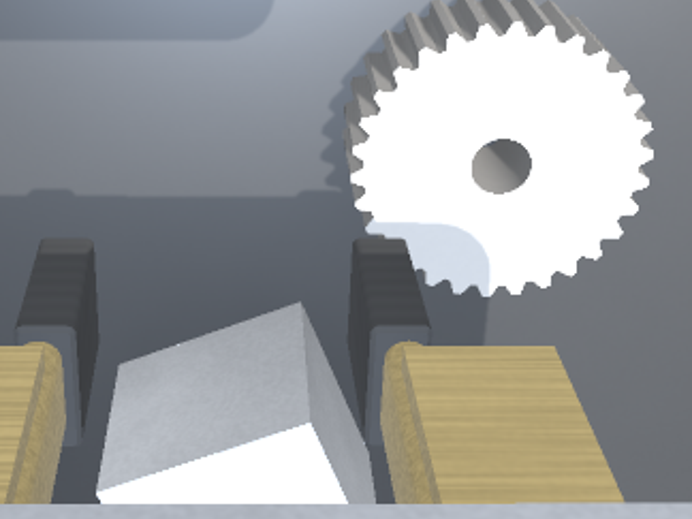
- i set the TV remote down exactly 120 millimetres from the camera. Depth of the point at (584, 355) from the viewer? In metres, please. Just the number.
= 0.179
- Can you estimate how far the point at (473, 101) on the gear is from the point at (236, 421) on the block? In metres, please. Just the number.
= 0.05
